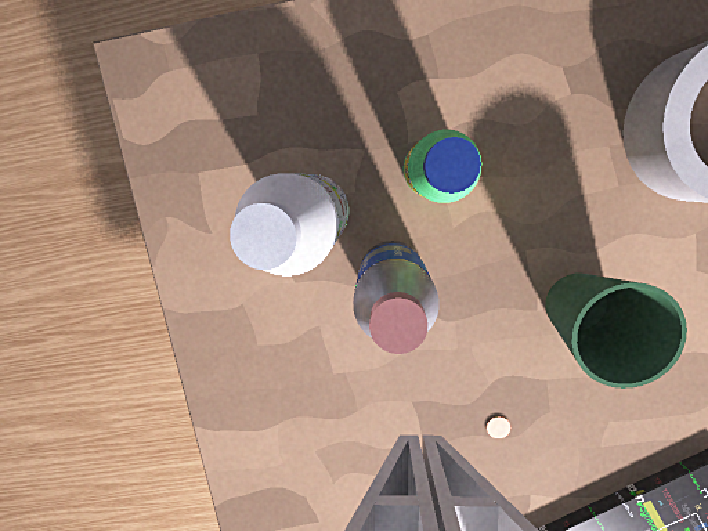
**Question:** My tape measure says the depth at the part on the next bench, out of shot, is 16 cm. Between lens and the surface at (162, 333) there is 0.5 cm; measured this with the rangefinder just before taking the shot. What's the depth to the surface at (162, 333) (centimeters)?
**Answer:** 0.5 cm can't be right. It looks like about 125.2 cm.

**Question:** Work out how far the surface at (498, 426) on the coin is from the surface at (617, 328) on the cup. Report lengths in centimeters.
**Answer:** ~12.3 cm

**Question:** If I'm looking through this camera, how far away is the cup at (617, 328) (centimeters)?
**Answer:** ~33.8 cm

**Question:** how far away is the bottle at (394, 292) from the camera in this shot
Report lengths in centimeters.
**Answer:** ~24.3 cm

